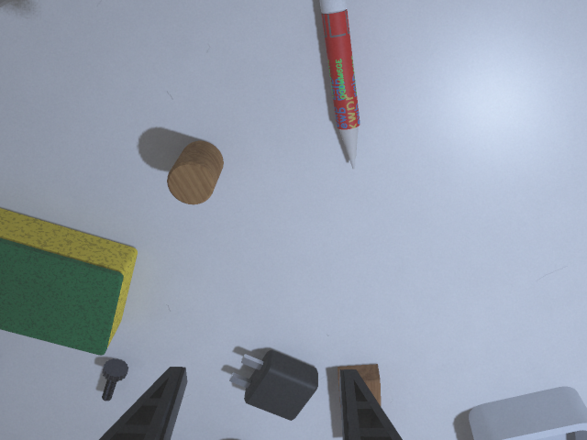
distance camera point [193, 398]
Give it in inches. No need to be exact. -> 18 inches
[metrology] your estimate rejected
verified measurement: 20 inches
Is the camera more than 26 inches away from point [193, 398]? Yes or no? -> no
